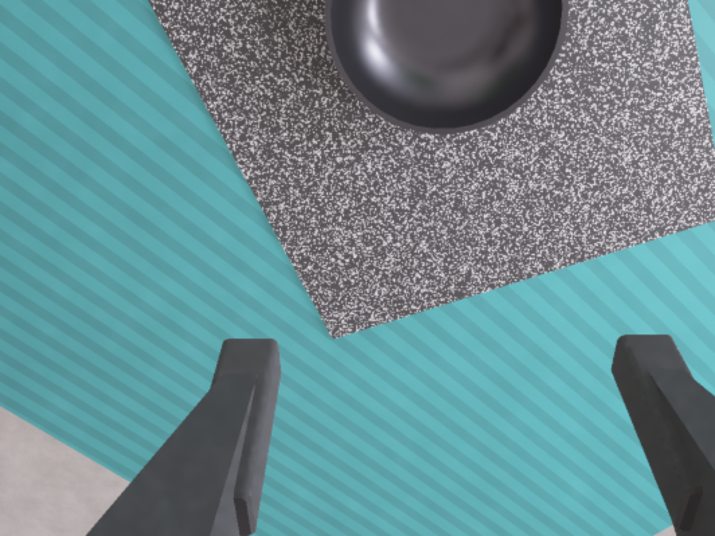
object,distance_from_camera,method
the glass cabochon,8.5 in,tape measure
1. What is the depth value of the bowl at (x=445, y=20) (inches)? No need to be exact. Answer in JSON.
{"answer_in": 14}
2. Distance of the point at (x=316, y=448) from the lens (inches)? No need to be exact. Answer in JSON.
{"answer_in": 21}
